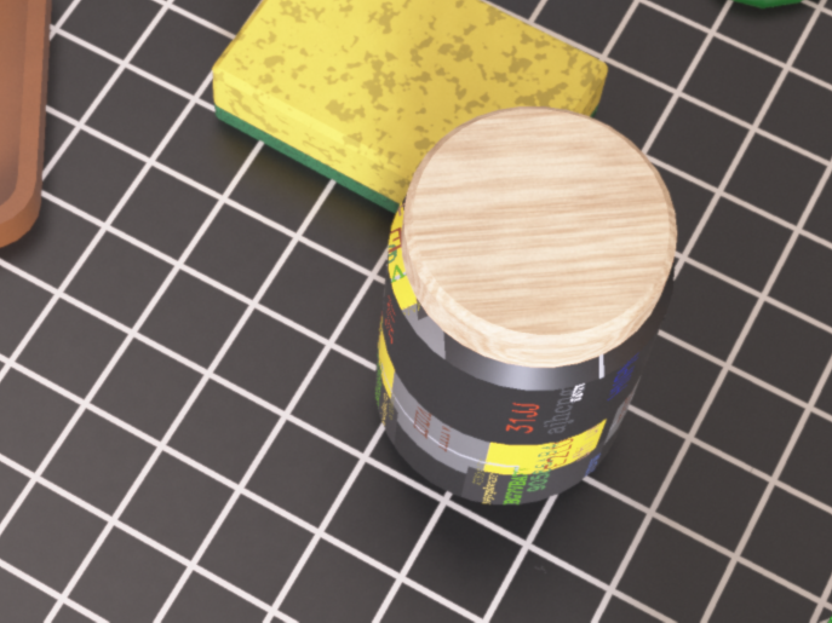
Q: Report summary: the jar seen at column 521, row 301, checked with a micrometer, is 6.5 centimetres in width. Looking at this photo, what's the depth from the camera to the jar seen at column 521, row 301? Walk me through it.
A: True size ≈ 6.5 cm (your figure)
Edge pixels: (384, 291), (663, 320)
Apparent size = sqrt((663 - 384)^2 + (320 - 291)^2) = 281 px
Focal length ≈ 1990 px
Depth = focal length * true size / apparent size = 1990 * 6.5 / 281 = 46.0 cm
